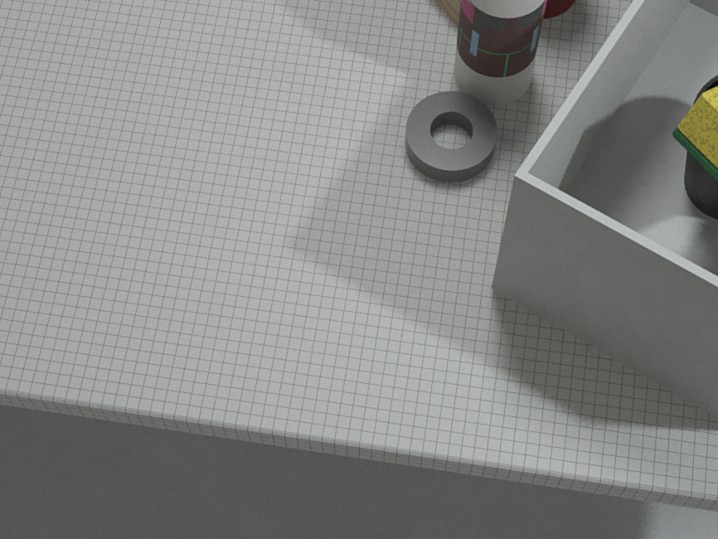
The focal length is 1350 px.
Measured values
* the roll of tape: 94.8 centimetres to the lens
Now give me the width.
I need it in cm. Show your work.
Distance from the camera = 94.8 cm, as given
Opposite edges: (405, 136), (496, 136)
Apparent span = 496 − 405 = 91 px
True span = distance from the camera × apparent span ÷ focal length = 94.8 × 91 ÷ 1350 = 6.4 cm
